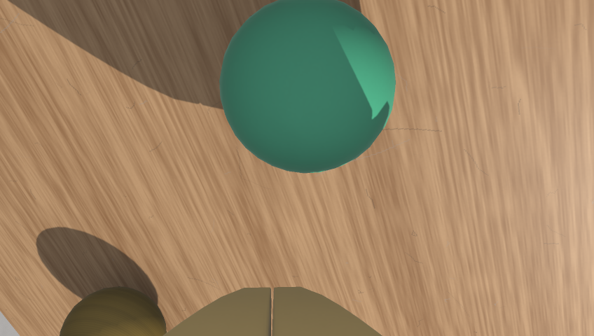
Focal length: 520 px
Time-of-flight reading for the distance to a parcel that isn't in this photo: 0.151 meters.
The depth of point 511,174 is 0.155 meters.
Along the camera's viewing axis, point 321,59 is 0.107 meters out.
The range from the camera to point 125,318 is 0.19 meters.
